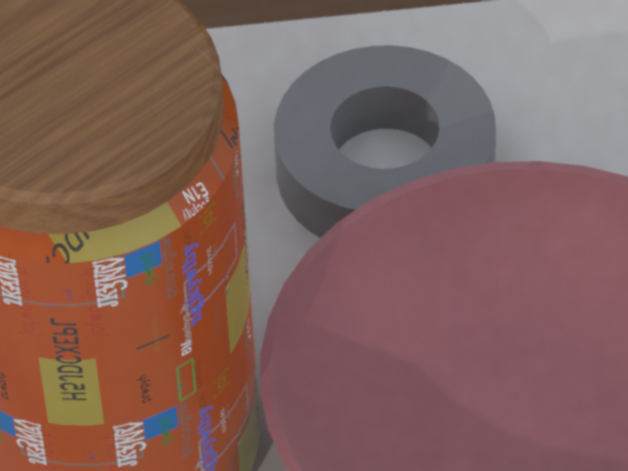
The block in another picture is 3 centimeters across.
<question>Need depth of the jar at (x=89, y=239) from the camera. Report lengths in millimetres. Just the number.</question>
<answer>825</answer>
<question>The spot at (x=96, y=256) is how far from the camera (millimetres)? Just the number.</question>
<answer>826</answer>
